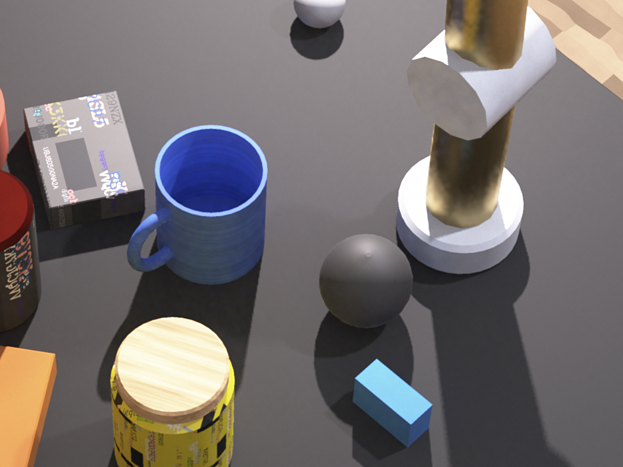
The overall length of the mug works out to 0.12 metres.
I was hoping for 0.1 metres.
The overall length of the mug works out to 0.12 metres.
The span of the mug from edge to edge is 0.08 metres.
